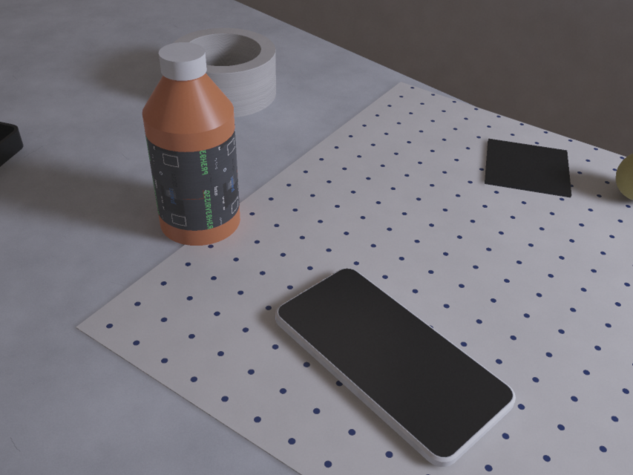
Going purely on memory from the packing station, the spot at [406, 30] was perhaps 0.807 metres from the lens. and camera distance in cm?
100.2
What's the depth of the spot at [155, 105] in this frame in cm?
44.2
